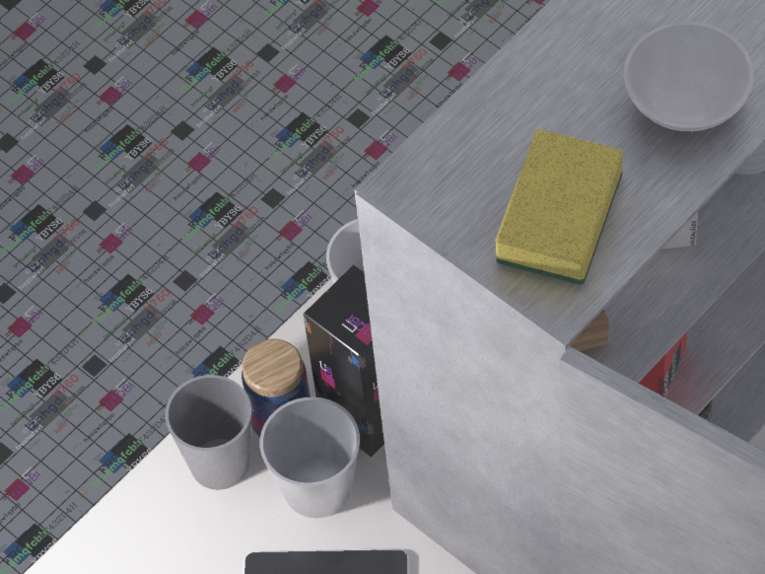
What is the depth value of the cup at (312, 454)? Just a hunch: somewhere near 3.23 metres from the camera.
Approximately 2.72 metres
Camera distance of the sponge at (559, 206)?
Approximately 2.18 metres
